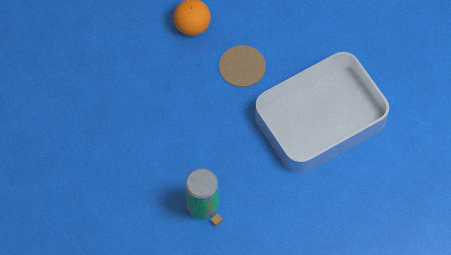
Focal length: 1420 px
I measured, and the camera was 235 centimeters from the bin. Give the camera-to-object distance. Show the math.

Depth = 235.0 cm, as given
So the depth is 235.0 cm.
